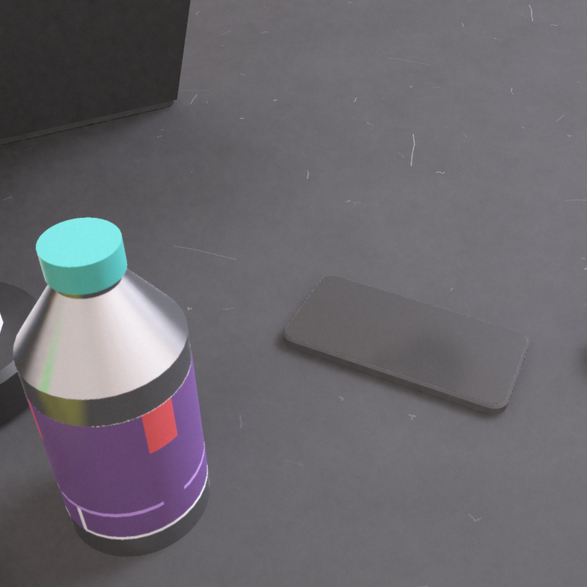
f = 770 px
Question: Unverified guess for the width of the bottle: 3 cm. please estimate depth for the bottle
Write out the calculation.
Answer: Physical span ≈ 6.5 cm
Opposite edges: (32, 413), (192, 357)
Apparent span = √((192 − 32)² + (413 − 357)²) = 170 px
Distance from the camera = focal length × physical span / apparent span = 770 × 6.5 / 170 = 29.4 cm
